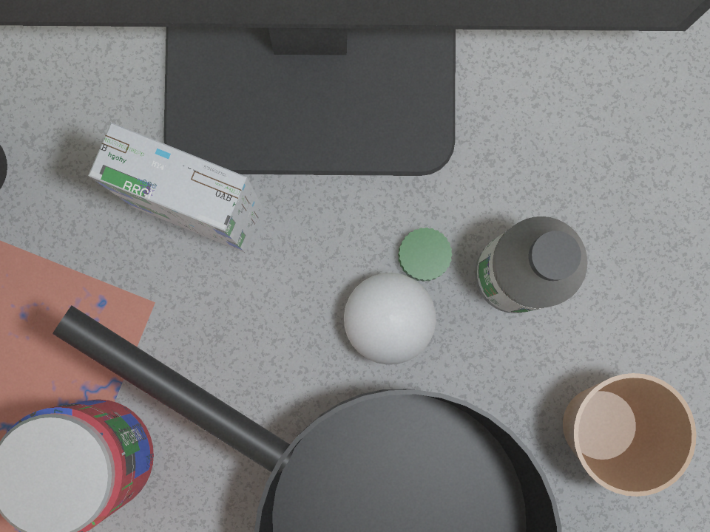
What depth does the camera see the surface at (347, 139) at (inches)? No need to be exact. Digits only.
35

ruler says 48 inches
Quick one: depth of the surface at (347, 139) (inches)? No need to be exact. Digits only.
48

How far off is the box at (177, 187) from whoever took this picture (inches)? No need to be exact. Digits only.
39

